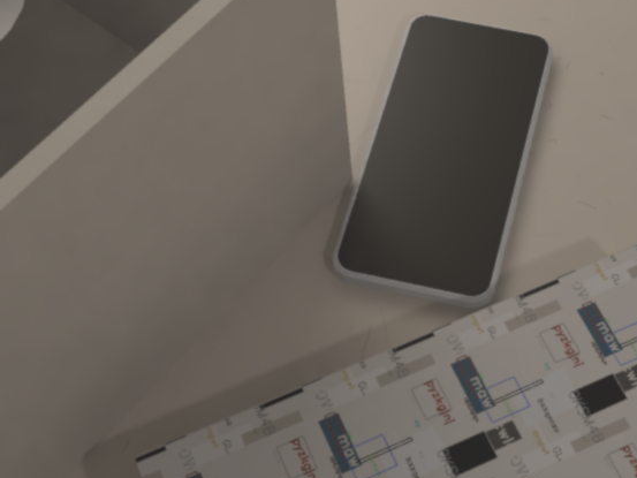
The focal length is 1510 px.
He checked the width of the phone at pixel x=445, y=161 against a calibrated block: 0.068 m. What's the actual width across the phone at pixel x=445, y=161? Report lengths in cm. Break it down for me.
Physical size ≈ 6.8 cm (given)
No estimate is needed, so the answer is 6.8 cm.
